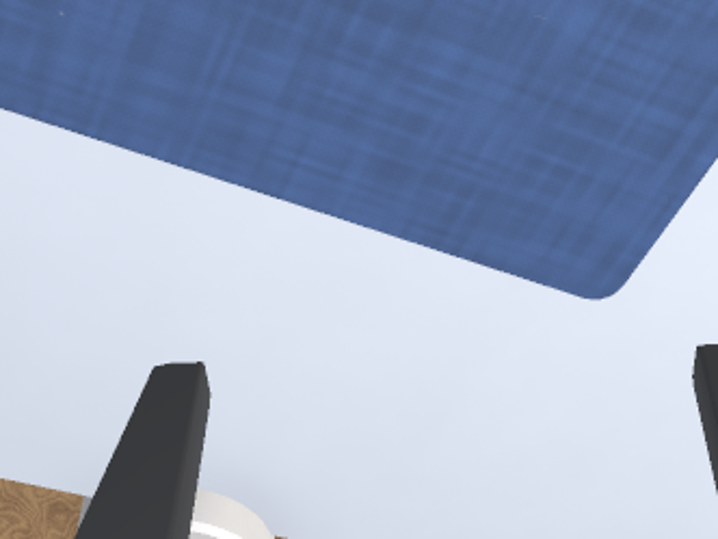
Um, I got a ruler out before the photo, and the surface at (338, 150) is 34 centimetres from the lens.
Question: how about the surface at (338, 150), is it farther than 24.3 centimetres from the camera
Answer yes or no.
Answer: Yes

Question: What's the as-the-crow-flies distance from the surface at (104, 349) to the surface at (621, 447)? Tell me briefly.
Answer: 16.7 centimetres

